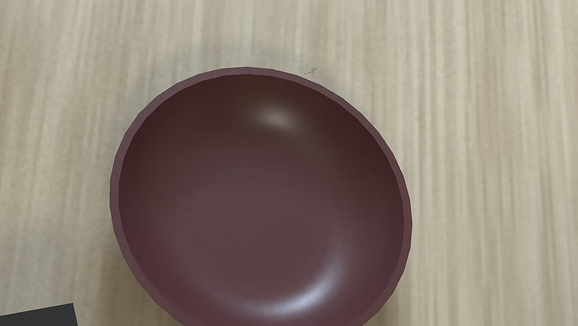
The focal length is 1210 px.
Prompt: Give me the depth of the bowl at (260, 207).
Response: The distance between the lens and the bowl at (260, 207) is 17.1 inches.

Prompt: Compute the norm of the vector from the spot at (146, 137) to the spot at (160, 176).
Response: A straight line from the spot at (146, 137) to the spot at (160, 176) would be 0.6 inches long.

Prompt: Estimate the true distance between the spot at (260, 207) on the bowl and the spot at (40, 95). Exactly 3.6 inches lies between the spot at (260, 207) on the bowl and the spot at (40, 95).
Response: Straight-line distance, the spot at (260, 207) on the bowl to the spot at (40, 95): 3.6 inches.

